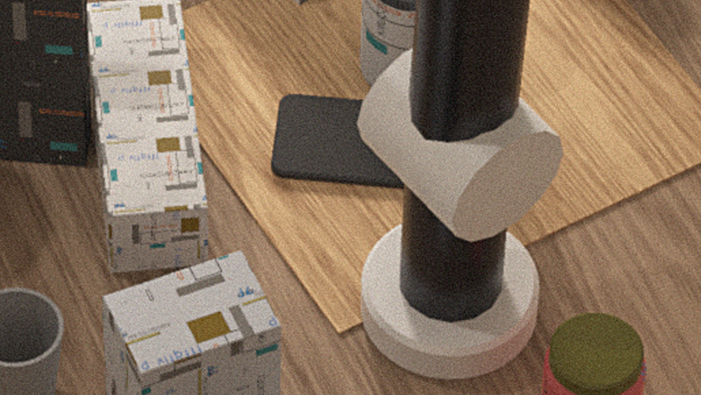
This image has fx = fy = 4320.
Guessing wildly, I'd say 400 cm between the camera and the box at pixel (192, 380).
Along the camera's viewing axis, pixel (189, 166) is 302 cm out.
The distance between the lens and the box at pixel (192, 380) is 282 cm.
